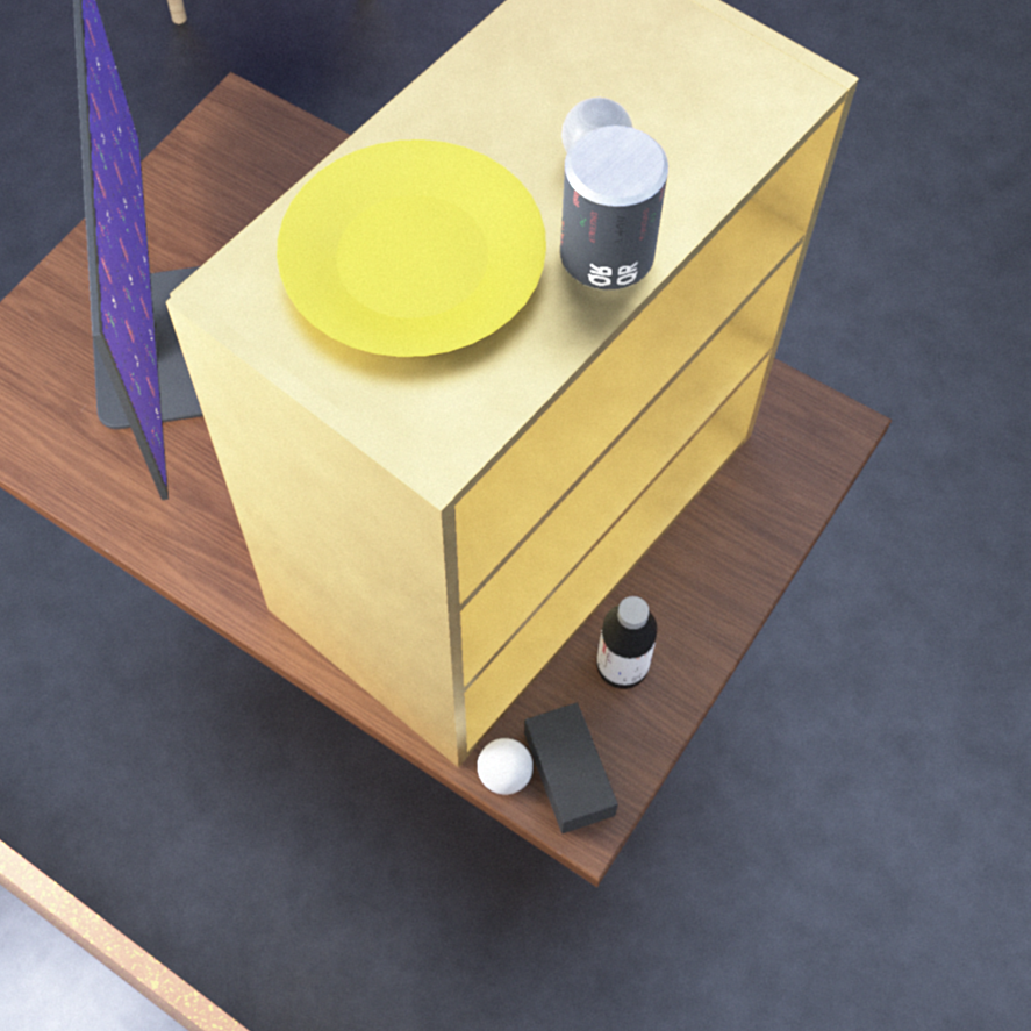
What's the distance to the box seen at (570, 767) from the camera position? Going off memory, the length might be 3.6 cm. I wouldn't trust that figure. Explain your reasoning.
Actual span ≈ 12.2 cm
Opposite edges: (549, 711), (591, 823)
Apparent span = √((591 - 549)² + (823 - 711)²) = 120 px
Focal length ≈ 1490 px
Distance = focal length × actual span / apparent span = 1490 × 12.2 / 120 = 151.5 cm
